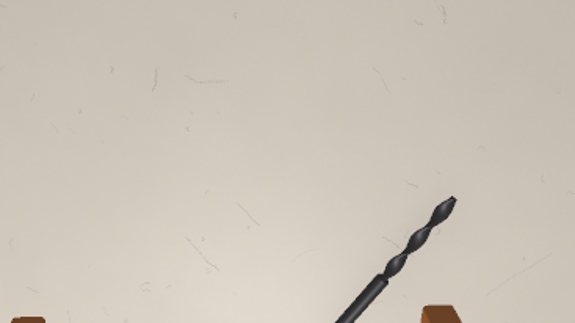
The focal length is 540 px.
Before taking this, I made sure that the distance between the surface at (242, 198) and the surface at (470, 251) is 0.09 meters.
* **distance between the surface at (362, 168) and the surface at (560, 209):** 0.07 meters.
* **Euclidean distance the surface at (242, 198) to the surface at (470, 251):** 0.09 meters.
